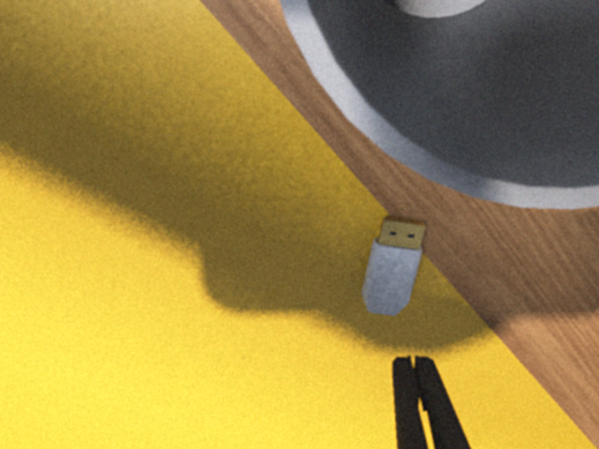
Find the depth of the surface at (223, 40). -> It's 16.5 cm away.
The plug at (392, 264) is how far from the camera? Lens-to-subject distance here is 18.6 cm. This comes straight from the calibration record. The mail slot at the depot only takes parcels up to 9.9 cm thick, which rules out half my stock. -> 18.6 cm, as you mentioned.
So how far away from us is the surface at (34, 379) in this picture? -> The camera is 22.6 cm from the surface at (34, 379).
